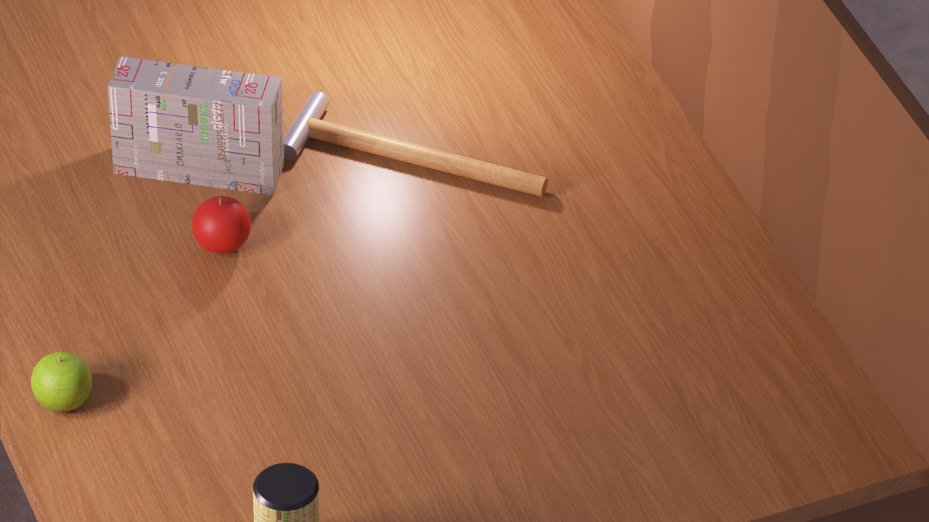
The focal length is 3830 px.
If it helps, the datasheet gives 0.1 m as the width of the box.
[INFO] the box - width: 0.1 m
